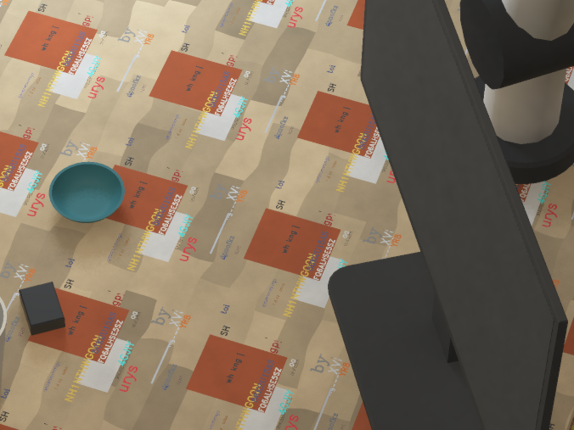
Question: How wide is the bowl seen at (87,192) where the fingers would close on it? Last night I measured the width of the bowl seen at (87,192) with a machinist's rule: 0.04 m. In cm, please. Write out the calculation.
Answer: True size ≈ 4.0 cm (from the question)
No estimate is needed, so the answer is 4.0 cm.
